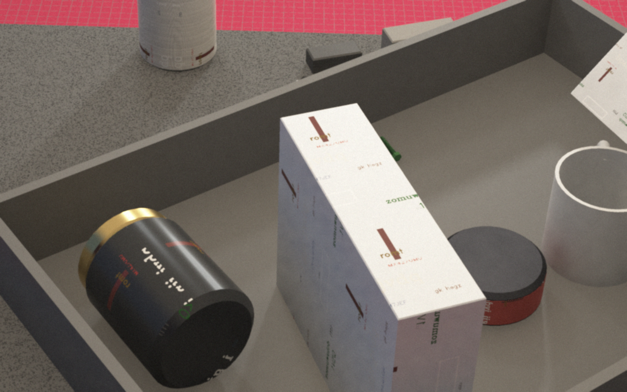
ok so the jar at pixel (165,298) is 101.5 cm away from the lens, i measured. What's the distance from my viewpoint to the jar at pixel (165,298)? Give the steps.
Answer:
Distance = 101.5 cm (your figure)
There's nothing to calculate: the depth is 101.5 cm.
